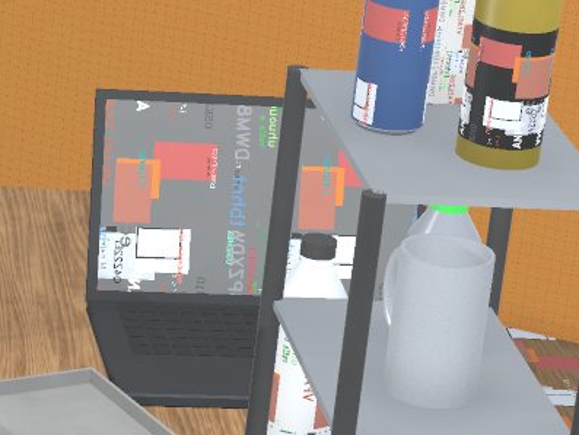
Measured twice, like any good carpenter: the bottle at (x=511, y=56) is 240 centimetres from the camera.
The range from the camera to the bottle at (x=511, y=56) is 240 centimetres.
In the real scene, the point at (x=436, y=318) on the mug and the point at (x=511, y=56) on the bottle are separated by 22 centimetres, point to point.
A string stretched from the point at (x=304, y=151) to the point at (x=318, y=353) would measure 62 centimetres.
